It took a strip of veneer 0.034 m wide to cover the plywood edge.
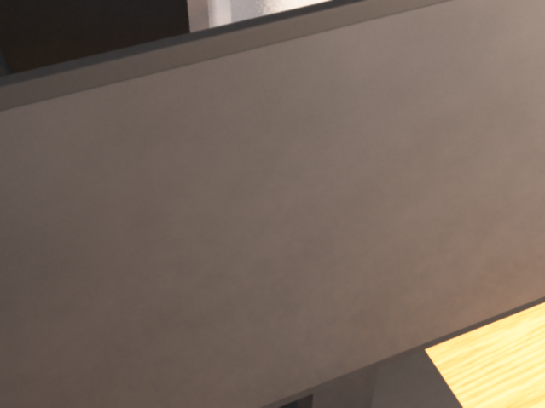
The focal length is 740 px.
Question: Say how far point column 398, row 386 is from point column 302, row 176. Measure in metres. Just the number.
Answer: 0.35

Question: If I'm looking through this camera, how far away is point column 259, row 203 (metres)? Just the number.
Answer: 0.359

